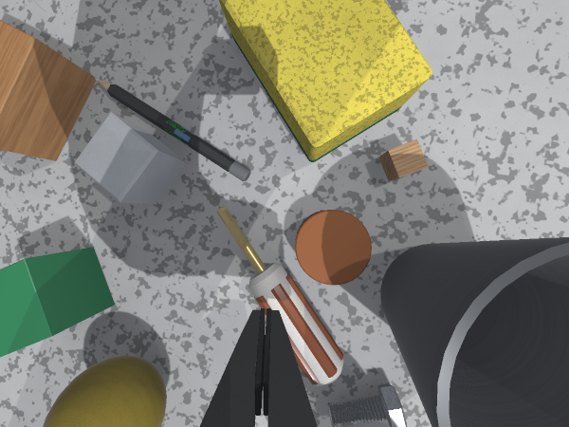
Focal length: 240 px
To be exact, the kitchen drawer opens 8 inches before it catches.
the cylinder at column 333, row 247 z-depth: 5.2 inches.
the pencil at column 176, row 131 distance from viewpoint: 5.9 inches.
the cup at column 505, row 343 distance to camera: 5.1 inches.
